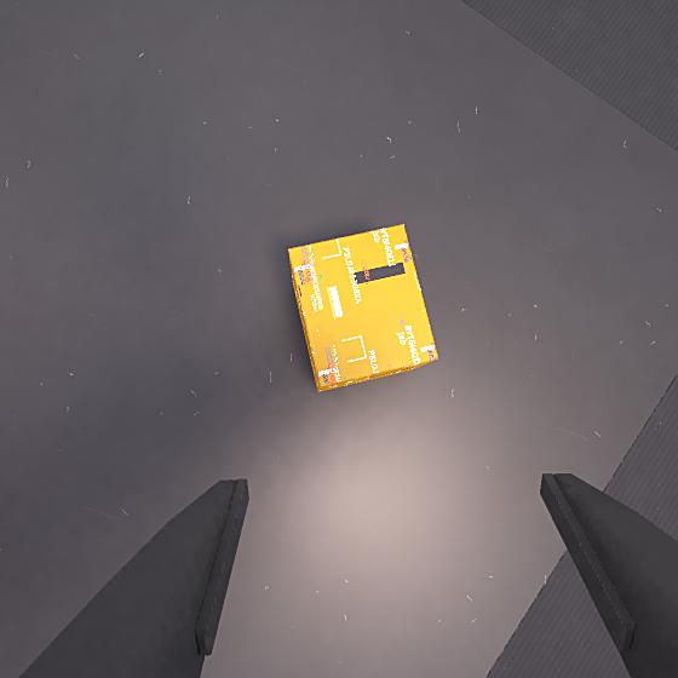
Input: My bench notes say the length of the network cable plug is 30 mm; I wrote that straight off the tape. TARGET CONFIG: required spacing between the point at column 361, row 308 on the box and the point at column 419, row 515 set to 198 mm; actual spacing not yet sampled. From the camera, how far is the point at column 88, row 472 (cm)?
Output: approximately 37 centimetres
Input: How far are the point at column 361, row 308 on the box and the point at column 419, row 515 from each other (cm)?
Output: approximately 16.1 centimetres
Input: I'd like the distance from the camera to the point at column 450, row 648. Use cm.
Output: approximately 36.7 centimetres
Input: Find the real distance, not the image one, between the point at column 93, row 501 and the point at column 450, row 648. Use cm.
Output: approximately 25.5 centimetres
